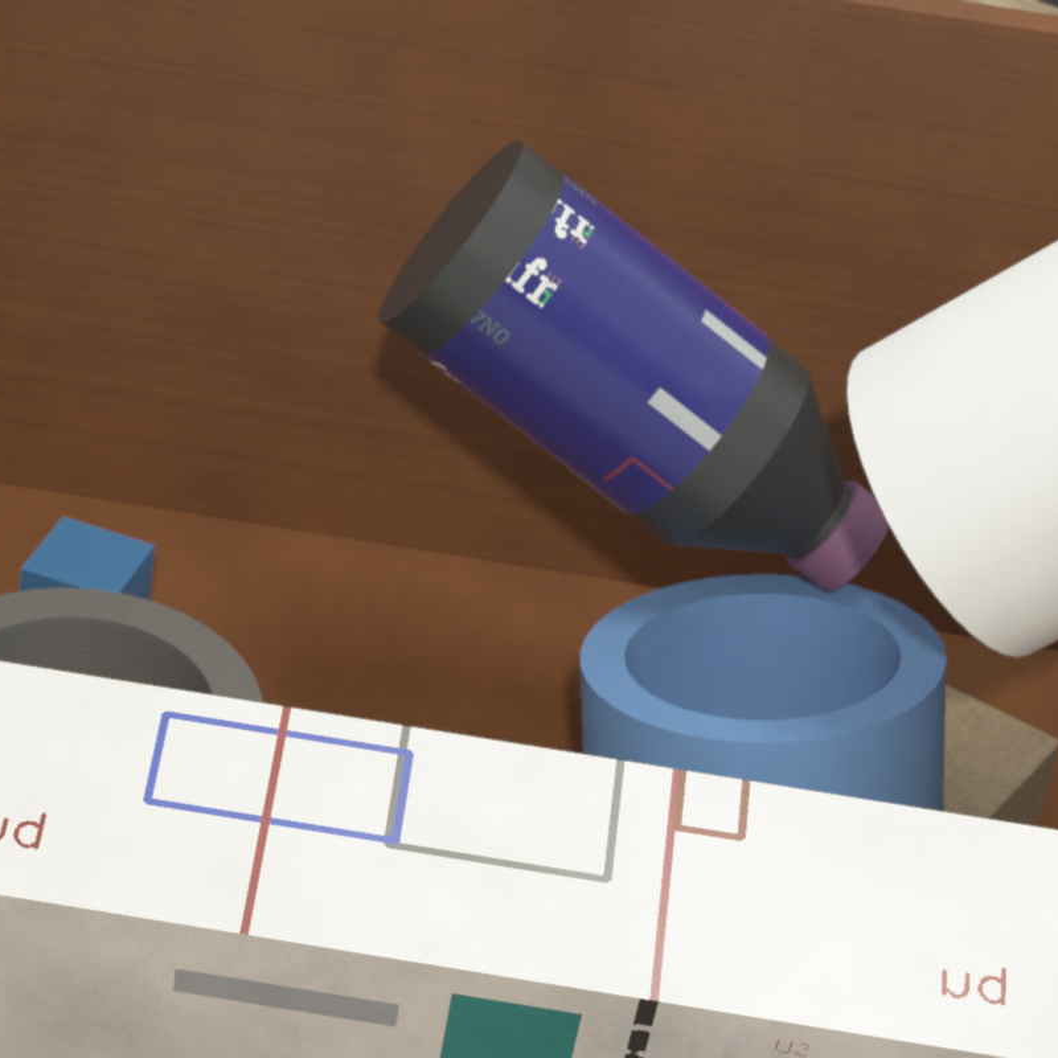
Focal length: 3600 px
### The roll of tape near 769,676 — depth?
I'd say 1.04 meters.

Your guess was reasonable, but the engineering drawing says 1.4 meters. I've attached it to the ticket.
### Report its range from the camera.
That's given as 1.4 meters.

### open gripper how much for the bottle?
0.084 meters

